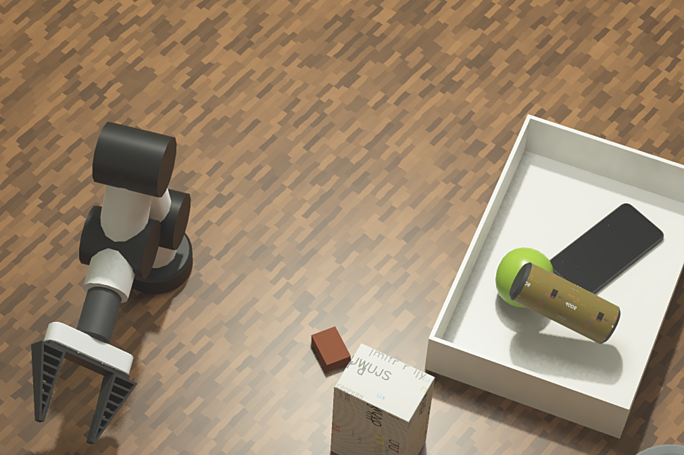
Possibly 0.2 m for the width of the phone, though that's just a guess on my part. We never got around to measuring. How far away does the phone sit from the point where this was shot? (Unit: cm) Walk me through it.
Physical span ≈ 7.5 cm
Edges: (589, 229), (623, 271)
Span in pixels = √((623 − 589)² + (271 − 229)²) = 54 px
Focal length ≈ 2000 px
Depth = focal length × physical span / span in pixels = 2000 × 7.5 / 54 = 277.8 cm
